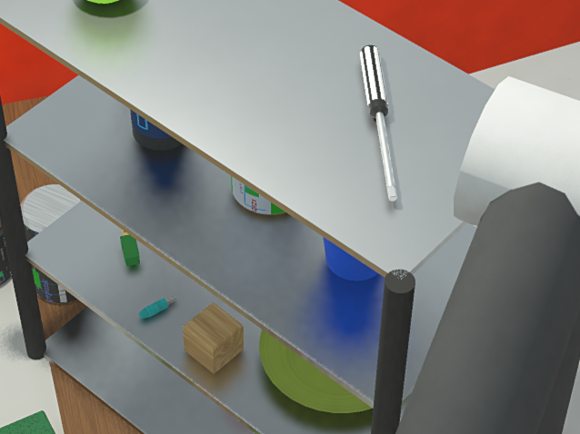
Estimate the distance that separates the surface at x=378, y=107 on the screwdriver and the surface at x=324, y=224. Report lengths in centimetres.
Approximately 11 cm.

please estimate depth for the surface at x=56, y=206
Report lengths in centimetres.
Its depth is about 152.6 cm.

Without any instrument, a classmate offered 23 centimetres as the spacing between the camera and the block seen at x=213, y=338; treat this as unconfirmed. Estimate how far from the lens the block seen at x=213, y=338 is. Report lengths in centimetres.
132.2 cm from the camera.

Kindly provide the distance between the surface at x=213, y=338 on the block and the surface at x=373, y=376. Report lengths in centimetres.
Just about 21.4 cm.

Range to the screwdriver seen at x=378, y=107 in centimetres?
Maybe 110.2 cm.

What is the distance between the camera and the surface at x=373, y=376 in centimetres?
Estimated at 115.3 cm.

